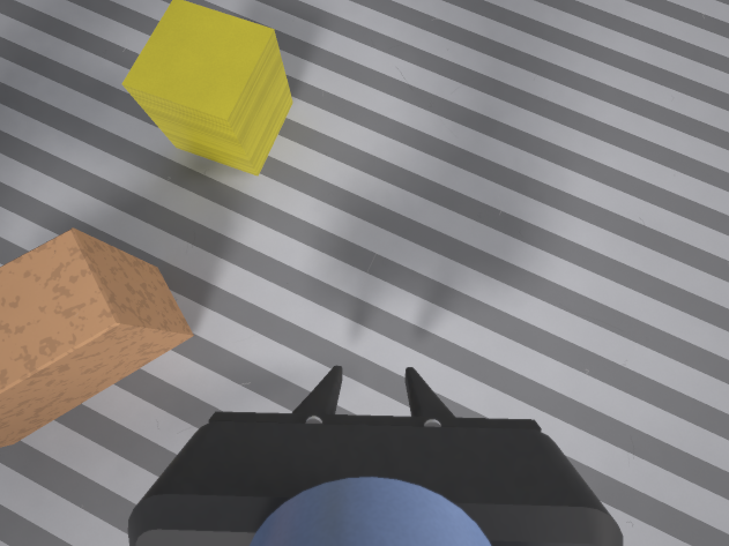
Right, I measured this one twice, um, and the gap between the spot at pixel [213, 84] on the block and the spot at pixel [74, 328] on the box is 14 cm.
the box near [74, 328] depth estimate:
16.2 cm
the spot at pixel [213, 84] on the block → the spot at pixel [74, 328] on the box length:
14 cm
